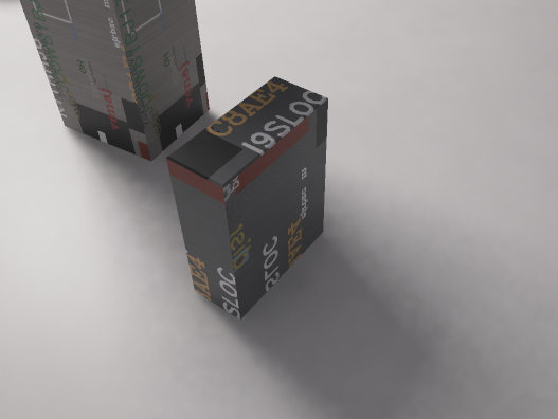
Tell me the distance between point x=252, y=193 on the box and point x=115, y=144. ~0.166 m.
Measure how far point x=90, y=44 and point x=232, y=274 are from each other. ~0.157 m.
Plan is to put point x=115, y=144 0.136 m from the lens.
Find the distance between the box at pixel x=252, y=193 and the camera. ~0.245 m.
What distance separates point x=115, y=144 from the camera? ~0.379 m.
